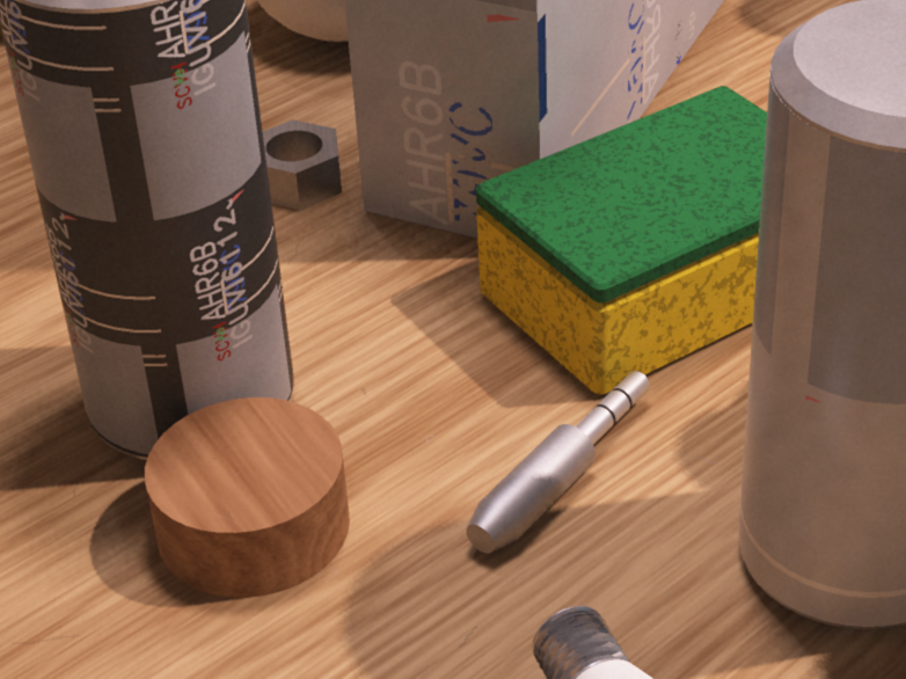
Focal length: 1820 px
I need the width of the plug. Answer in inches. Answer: 0.5 inches
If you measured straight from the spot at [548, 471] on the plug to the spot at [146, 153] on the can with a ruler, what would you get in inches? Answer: 4.7 inches
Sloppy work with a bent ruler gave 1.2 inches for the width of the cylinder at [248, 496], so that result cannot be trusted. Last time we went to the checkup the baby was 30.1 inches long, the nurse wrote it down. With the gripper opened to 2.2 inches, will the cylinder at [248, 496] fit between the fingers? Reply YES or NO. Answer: YES
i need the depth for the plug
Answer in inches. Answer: 16.9 inches
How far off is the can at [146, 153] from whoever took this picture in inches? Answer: 15.5 inches
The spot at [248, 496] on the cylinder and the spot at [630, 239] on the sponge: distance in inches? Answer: 4.6 inches
